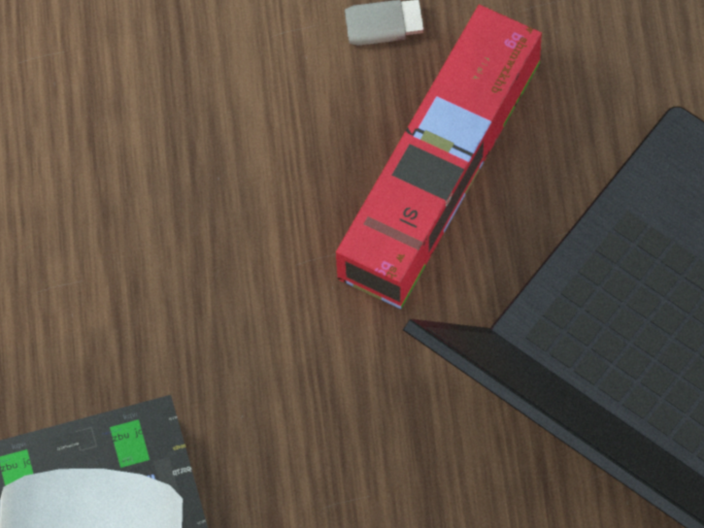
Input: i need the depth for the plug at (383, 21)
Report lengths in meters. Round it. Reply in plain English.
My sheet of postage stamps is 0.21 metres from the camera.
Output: 2 metres, roughly.
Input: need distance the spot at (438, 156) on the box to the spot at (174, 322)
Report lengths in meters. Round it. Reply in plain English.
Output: 0.2 metres or so.
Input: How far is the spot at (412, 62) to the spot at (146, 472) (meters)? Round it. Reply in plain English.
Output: That's roughly 0.3 metres.
